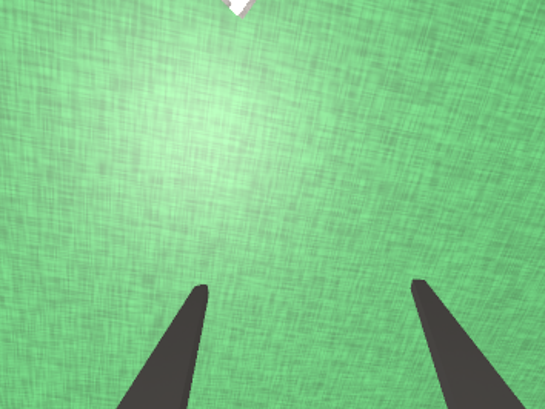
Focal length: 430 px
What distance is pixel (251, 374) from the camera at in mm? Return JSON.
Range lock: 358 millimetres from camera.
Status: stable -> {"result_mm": 358}
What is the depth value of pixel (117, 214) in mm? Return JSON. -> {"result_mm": 305}
